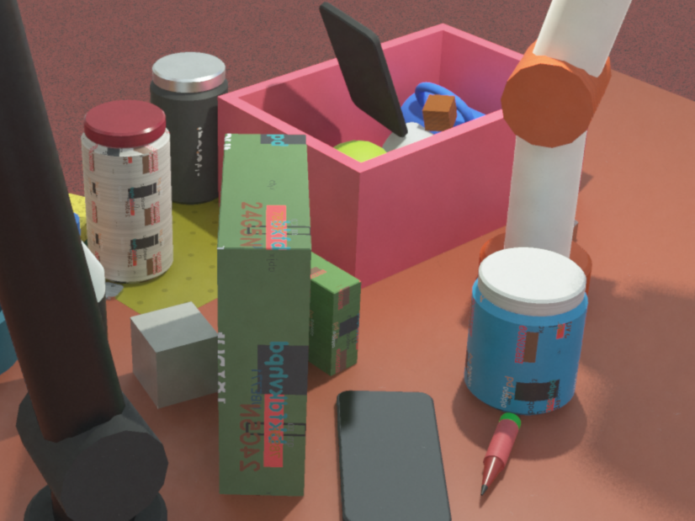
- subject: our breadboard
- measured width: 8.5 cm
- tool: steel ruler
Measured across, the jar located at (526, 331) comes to 8.4 cm.
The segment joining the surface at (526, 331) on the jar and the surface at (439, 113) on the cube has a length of 35.2 cm.
